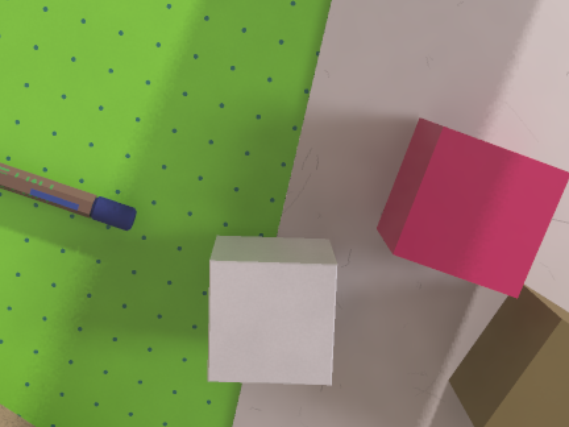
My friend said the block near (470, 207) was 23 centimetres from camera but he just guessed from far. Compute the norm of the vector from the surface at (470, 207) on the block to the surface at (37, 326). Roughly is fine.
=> 14 centimetres or so.
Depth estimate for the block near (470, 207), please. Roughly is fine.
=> Depth: 24 centimetres.
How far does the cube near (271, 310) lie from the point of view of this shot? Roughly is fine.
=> The camera is 24 centimetres from the cube near (271, 310).
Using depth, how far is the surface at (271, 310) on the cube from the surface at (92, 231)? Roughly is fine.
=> I get 7 centimetres.
